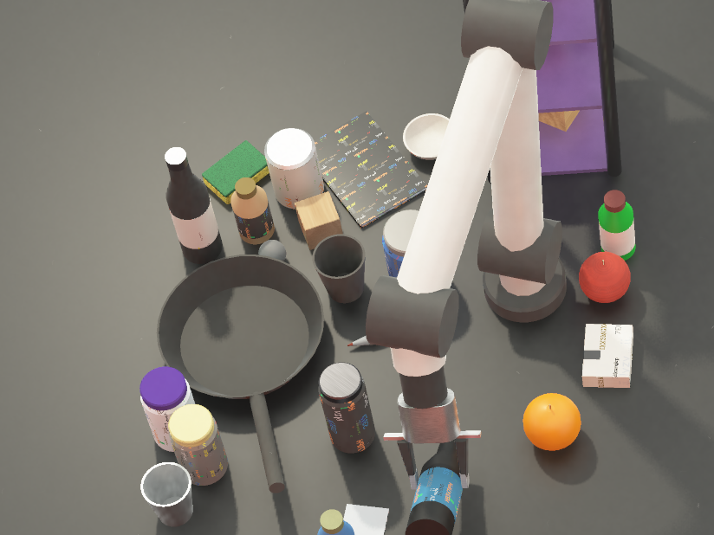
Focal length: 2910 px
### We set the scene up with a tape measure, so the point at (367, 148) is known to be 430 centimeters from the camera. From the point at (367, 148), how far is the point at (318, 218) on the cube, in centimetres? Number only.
17

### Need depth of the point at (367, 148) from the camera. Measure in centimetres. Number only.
430

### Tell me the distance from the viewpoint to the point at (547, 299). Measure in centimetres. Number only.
409

